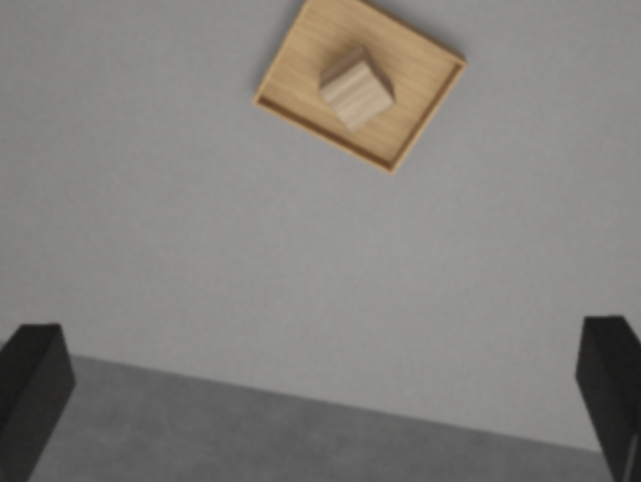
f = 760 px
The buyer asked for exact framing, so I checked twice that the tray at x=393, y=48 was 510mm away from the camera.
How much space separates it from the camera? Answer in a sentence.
The depth is 510mm.
